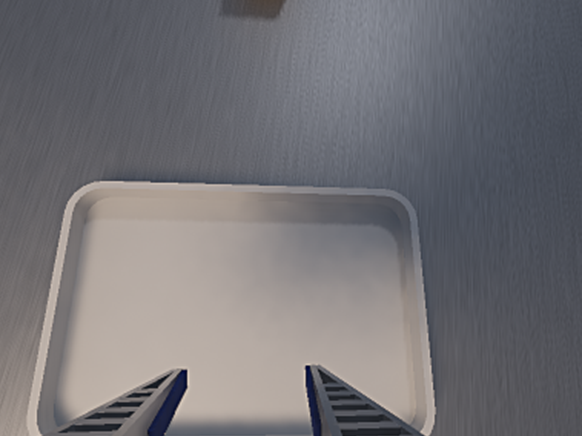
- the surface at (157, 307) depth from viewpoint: 17.5cm
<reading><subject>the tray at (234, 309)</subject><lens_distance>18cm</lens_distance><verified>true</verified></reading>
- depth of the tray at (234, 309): 18cm
